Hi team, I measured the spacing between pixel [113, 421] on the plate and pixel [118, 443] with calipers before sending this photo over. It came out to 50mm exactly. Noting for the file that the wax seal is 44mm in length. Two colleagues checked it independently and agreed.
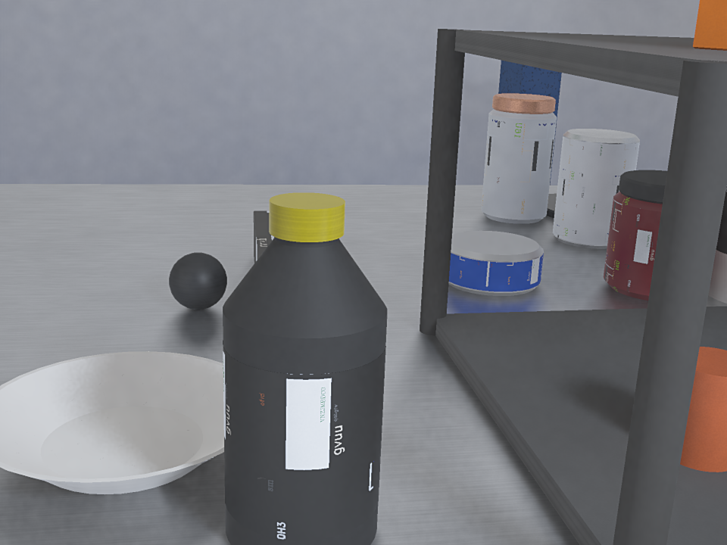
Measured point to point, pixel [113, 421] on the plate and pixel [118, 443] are 50mm apart.
